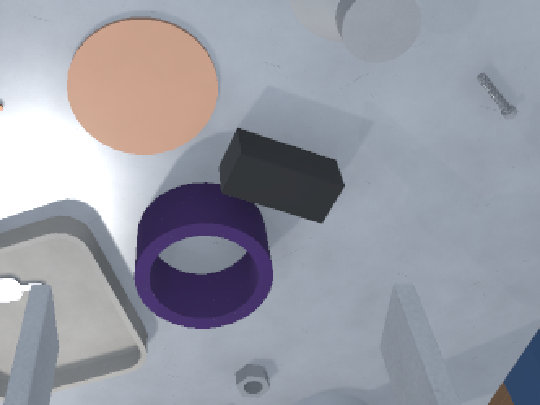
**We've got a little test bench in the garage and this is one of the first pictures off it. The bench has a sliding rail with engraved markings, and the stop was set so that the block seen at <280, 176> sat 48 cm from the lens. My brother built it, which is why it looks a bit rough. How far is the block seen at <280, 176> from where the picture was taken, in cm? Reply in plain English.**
The distance from the camera to the block seen at <280, 176> is 48 cm.

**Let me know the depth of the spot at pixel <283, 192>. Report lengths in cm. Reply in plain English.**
The distance between the lens and the spot at pixel <283, 192> is 48.8 cm.

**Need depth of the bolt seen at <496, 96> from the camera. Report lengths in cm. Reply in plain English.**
The camera is separated from the bolt seen at <496, 96> by 49.3 cm.

